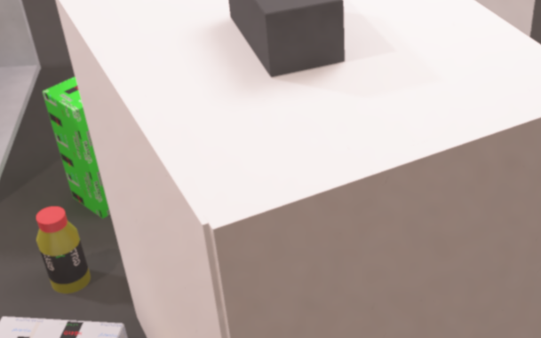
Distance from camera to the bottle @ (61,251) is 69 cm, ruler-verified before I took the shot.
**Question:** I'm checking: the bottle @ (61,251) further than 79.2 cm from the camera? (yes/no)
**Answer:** No.

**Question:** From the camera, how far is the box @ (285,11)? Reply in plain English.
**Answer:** It's 40.7 cm away.

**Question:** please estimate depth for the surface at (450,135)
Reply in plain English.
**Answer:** 37.5 cm from the camera.

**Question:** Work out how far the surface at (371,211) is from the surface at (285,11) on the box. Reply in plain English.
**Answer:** It comes to 10.9 cm.

